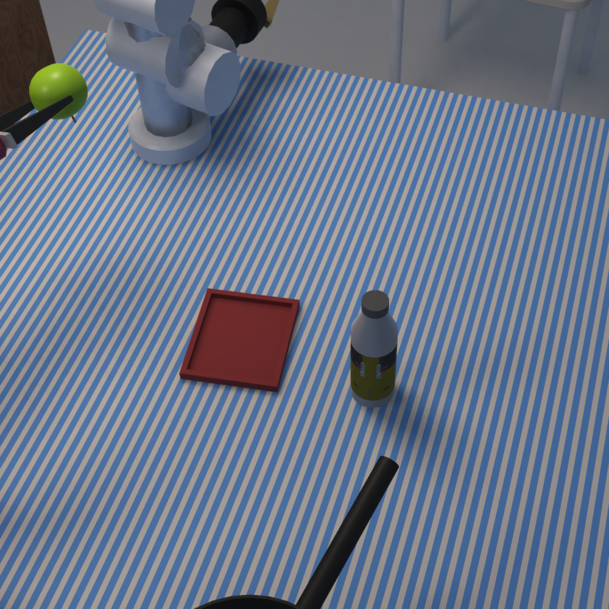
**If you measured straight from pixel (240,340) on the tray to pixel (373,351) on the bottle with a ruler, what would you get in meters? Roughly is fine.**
0.22 meters

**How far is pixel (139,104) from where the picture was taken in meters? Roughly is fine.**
1.59 meters

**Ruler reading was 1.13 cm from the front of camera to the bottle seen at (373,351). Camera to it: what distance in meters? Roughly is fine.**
That 1.13 cm doesn't fit this picture. I'd estimate 1.13 meters.

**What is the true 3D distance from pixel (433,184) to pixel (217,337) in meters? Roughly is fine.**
0.4 meters

